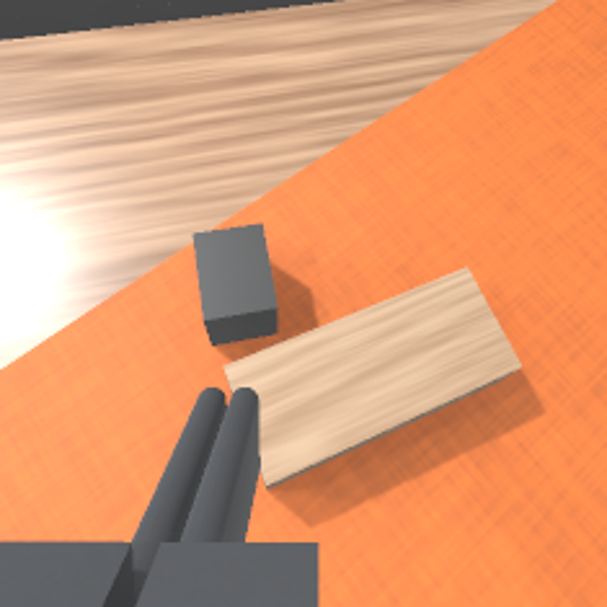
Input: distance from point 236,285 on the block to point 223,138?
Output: I get 8.1 cm.
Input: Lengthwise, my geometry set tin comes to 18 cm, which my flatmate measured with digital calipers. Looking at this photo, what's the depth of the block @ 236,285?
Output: Close to 19.8 cm.
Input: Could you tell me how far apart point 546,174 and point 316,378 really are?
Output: The distance is about 13 cm.
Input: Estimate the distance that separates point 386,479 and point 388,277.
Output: Around 6.7 cm.
